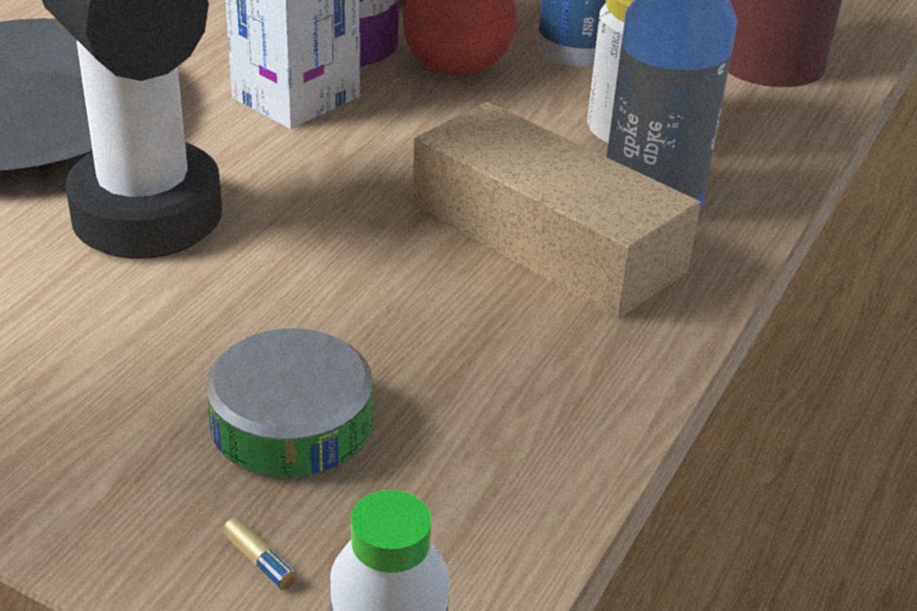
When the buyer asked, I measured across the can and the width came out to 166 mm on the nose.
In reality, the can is 166 mm wide.
